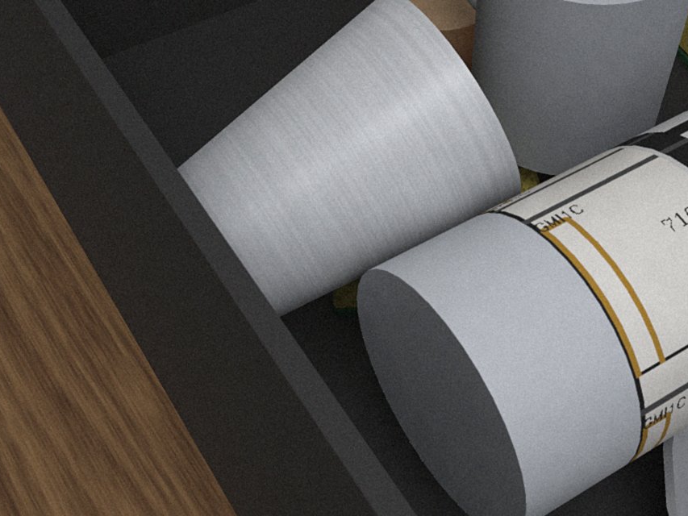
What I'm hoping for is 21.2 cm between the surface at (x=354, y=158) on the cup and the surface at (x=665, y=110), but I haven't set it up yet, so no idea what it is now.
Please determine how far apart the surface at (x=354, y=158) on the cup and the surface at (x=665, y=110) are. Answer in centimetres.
about 26 cm
